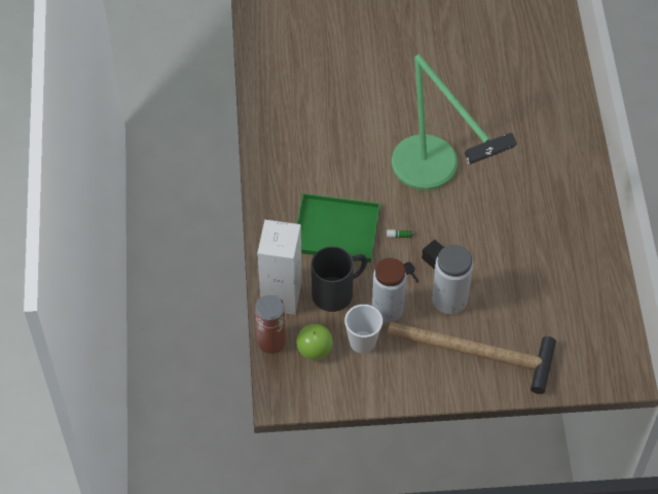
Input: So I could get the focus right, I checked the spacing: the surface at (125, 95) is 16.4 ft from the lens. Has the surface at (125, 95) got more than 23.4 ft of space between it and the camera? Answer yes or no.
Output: no
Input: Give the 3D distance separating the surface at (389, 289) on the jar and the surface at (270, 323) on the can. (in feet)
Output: approx. 0.8 ft
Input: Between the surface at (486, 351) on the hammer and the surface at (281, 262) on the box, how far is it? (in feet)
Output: approx. 1.5 ft
